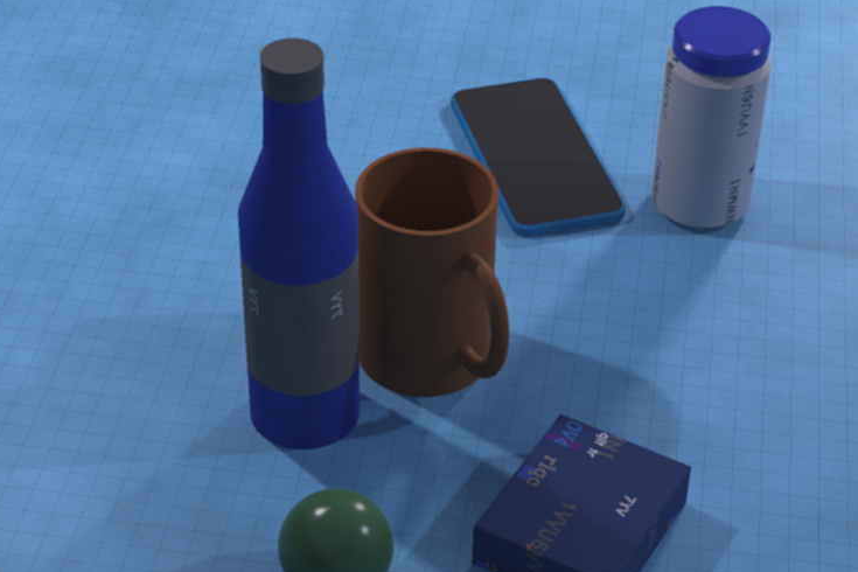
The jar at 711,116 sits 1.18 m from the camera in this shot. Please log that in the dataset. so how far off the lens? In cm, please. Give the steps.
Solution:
Distance from the camera = 118.0 cm (your figure)
There's nothing to calculate: the depth is 118.0 cm.
